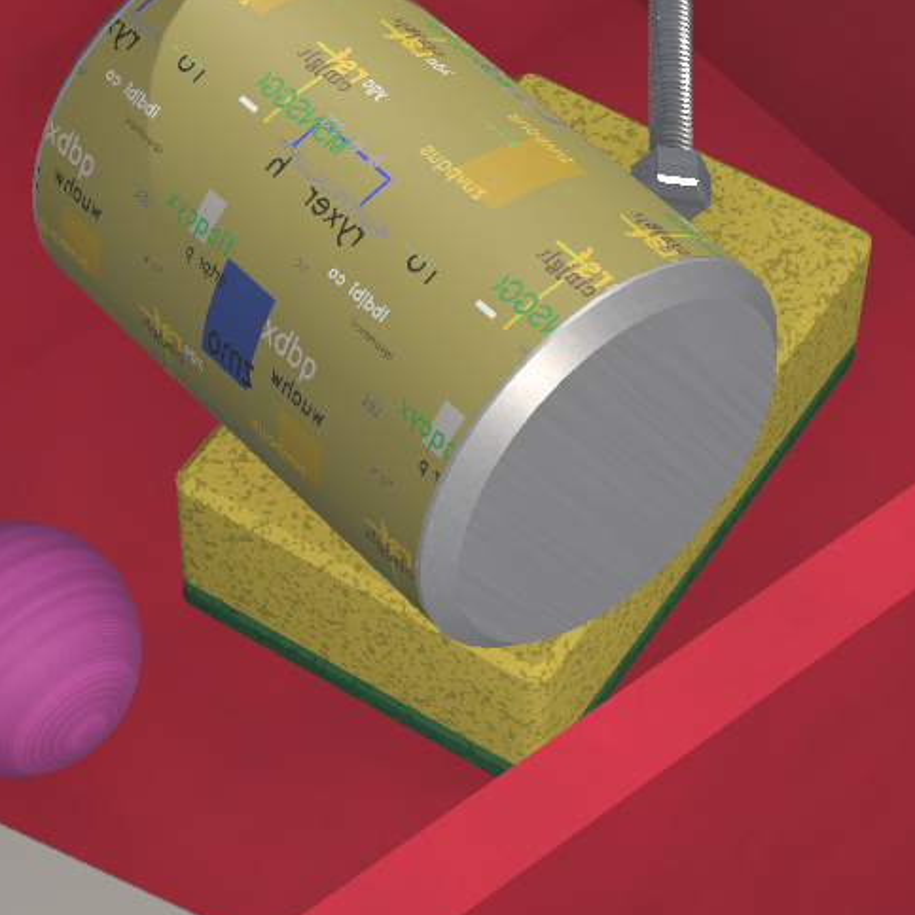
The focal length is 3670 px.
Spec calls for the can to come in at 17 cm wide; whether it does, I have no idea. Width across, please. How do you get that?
Depth ~ 58.6 cm
Endpoints: (246, 445), (552, 111)
Apparent size = sqrt((552 - 246)**2 + (445 - 111)**2) = 453 px
Real size = depth * apparent size / focal length = 58.6 * 453 / 3670 = 7.2 cm
